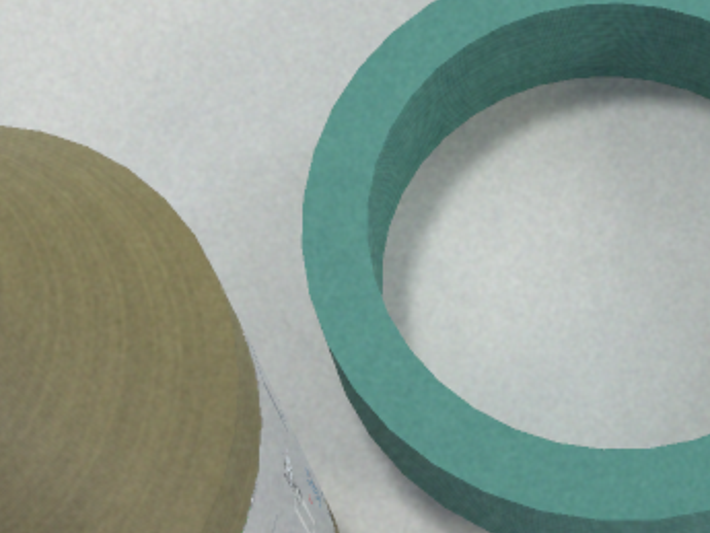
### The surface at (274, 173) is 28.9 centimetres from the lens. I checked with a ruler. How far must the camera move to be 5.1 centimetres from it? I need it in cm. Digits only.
23.8

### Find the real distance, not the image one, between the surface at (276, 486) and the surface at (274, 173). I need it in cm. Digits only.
11

